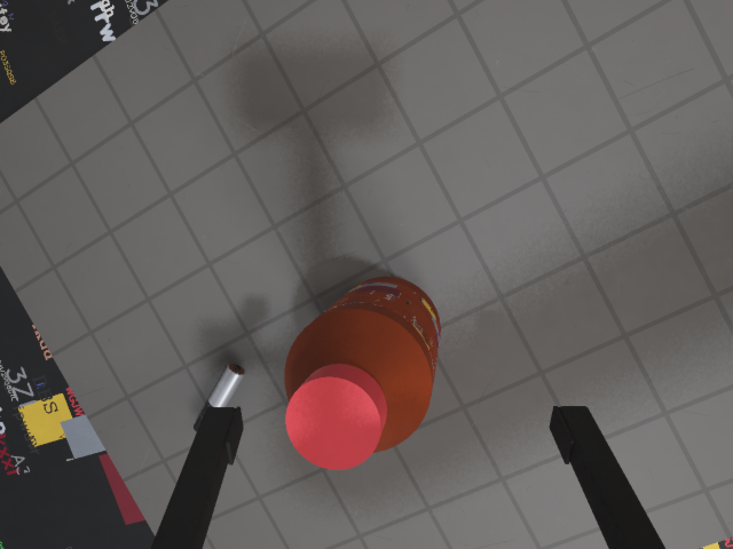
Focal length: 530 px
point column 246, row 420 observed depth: 0.302 metres
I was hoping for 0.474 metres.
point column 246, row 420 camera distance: 0.302 metres
